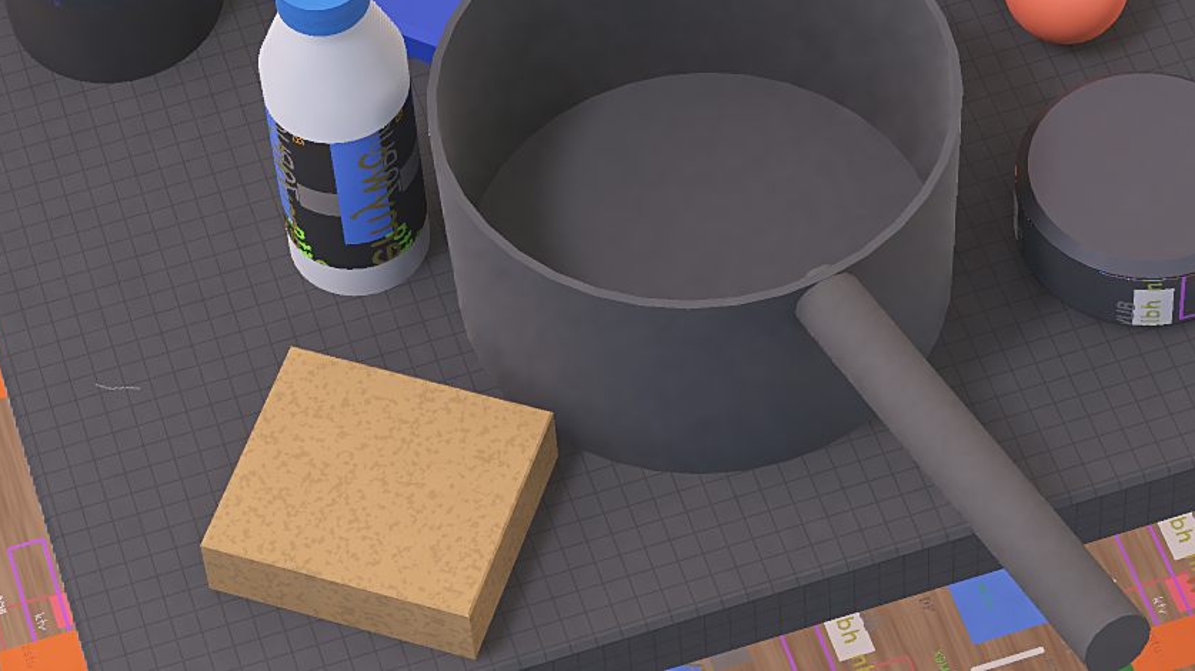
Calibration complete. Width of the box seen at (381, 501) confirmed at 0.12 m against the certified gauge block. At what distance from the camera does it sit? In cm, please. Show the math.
Actual span ≈ 12.0 cm (given)
Edges: (239, 462), (523, 538)
Apparent span = √((523 − 239)² + (538 − 462)²) = 294 px
Focal length ≈ 4730 px
Depth = focal length × actual span ÷ apparent span = 4730 × 12.0 ÷ 294 = 193.1 cm
